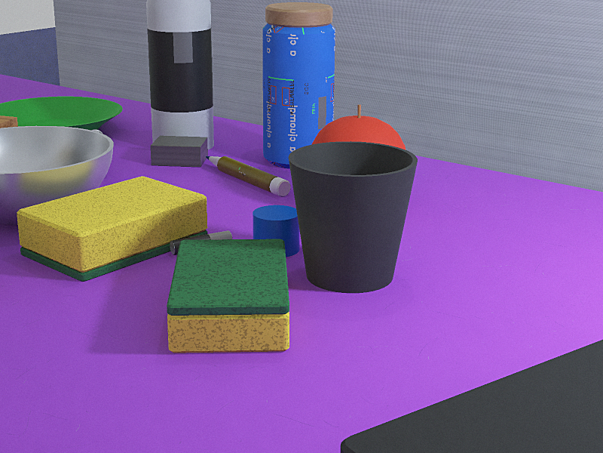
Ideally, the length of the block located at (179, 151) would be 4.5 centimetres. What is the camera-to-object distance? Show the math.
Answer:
Actual size: about 5.2 cm
Edge pixels: (150, 150), (207, 152)
Size in pixels = sqrt((207 - 150)^2 + (152 - 150)^2) = 57 px
Focal length: about 950 px
Depth = focal length * actual size / size in pixels = 950 * 5.2 / 57 = 86.7 cm
